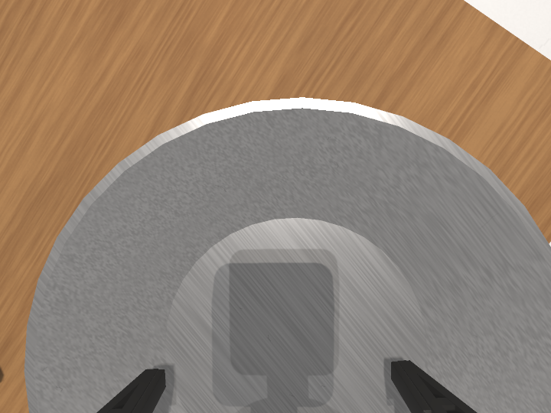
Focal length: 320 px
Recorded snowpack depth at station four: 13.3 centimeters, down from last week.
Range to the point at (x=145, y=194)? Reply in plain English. About 10.1 centimeters.
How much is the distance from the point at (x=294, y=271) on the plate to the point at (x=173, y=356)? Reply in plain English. The distance is about 5.6 centimeters.
